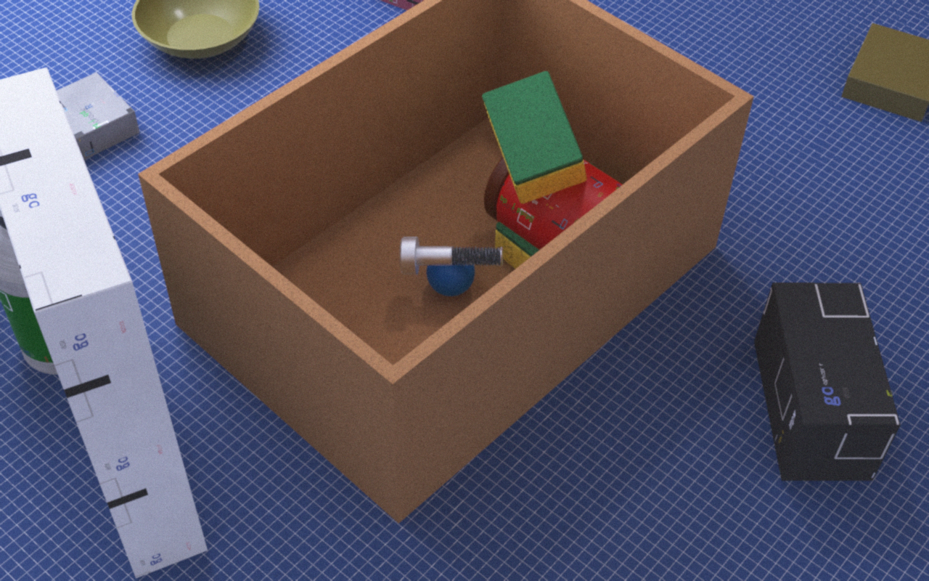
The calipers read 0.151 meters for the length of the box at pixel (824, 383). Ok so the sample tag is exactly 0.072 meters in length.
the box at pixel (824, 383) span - 0.151 meters
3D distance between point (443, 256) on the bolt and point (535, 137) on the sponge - 0.118 meters
